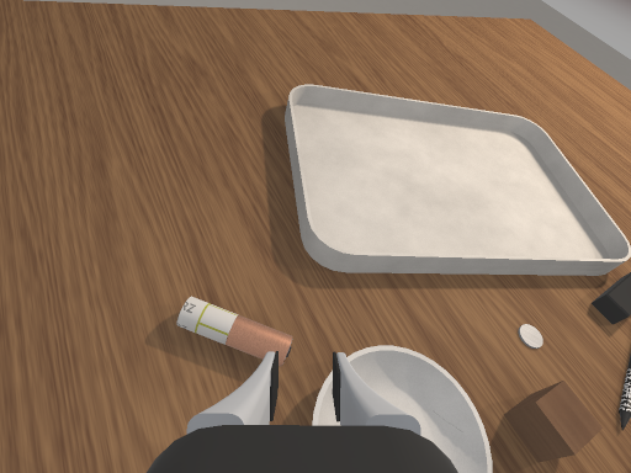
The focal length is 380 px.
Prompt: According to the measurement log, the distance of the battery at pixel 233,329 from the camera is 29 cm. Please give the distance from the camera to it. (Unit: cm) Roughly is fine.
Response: 29 cm.

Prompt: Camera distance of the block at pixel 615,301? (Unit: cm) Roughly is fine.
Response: ~41 cm.

